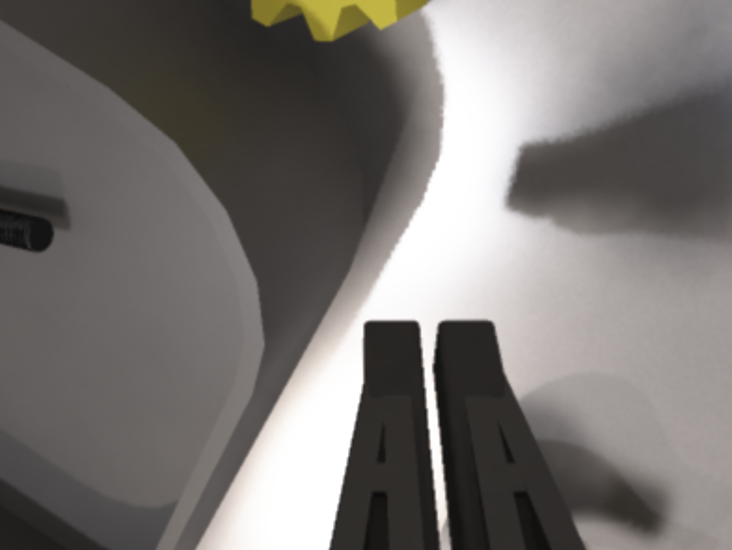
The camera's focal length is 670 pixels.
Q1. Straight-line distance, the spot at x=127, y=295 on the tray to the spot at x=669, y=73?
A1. Approx. 4.7 inches

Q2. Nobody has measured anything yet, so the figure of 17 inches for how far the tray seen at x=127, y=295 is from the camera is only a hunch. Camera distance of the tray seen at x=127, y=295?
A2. Approx. 6.1 inches

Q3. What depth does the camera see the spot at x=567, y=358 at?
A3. Approx. 5 inches

